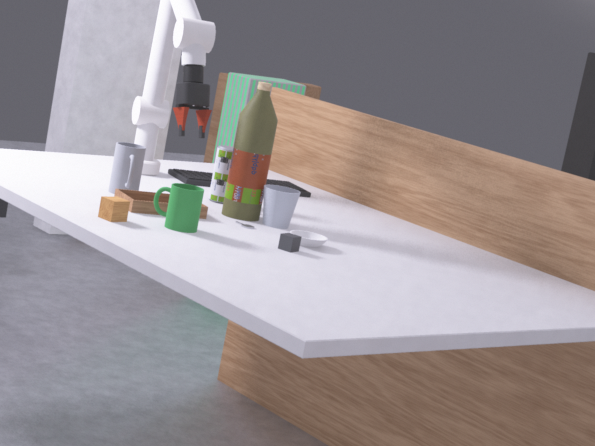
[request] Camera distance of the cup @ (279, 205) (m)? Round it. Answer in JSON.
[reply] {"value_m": 2.9}
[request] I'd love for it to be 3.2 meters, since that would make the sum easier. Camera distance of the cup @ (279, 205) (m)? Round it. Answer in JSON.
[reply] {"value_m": 2.9}
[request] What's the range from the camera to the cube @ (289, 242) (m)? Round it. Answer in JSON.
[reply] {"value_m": 2.7}
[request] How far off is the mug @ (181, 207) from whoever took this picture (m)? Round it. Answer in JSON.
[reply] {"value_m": 2.7}
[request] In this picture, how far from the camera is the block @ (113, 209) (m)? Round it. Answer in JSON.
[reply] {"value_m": 2.6}
